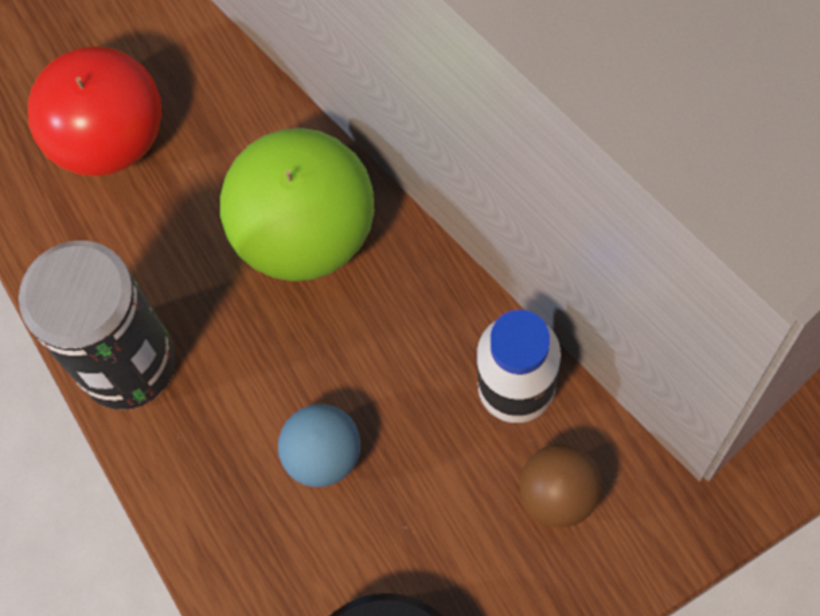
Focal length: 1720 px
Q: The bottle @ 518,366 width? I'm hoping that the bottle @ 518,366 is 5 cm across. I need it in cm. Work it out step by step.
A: Depth ≈ 86.6 cm
Opposite edges: (477, 365), (558, 365)
Apparent size = 558 - 477 = 81 px
Actual size = depth × apparent size / focal length = 86.6 × 81 / 1720 = 4.1 cm
